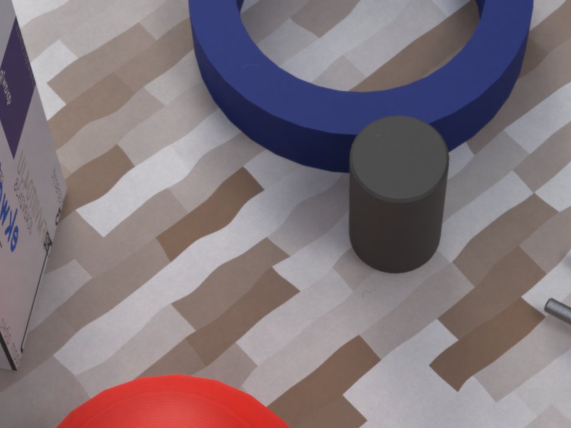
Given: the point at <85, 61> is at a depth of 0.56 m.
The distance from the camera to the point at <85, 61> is 0.56 m.
